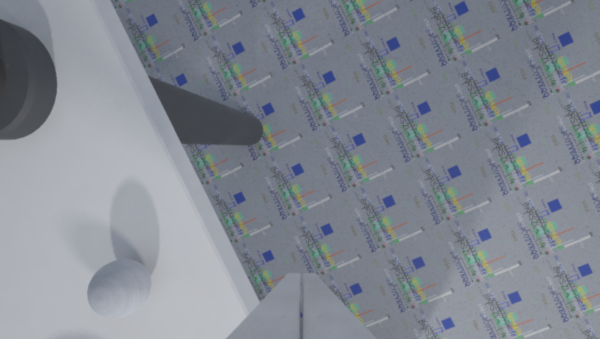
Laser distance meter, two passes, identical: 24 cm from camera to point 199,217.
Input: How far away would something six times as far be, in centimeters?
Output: 144 cm
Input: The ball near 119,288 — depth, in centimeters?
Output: approx. 21 cm
